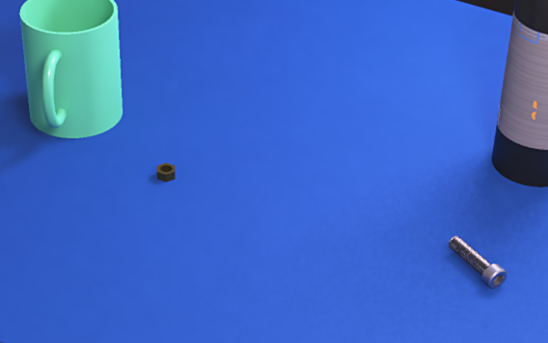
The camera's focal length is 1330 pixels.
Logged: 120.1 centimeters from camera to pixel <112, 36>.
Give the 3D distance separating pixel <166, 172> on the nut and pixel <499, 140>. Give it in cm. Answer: about 29.6 centimeters
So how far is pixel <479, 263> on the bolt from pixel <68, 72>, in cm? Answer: about 40.1 centimeters
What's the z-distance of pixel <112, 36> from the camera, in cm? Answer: 120.1 centimeters
